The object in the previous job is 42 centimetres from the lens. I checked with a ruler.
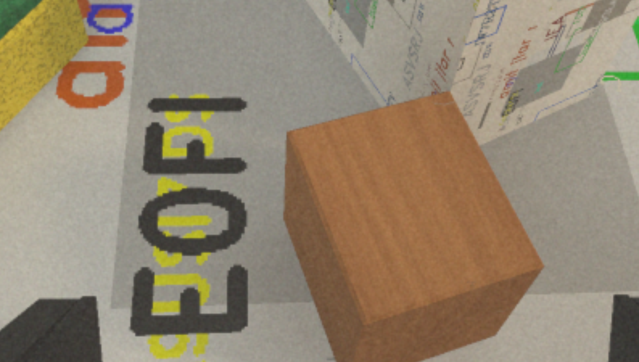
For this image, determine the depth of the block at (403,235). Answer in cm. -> ~14.7 centimetres
